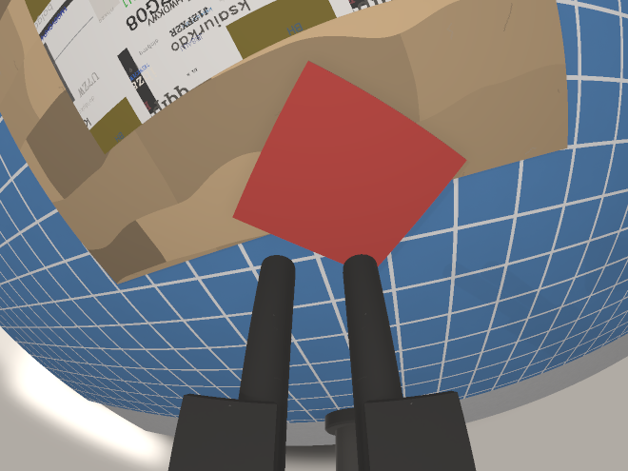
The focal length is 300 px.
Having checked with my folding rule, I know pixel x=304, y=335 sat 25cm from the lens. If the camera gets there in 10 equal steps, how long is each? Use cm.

2.5

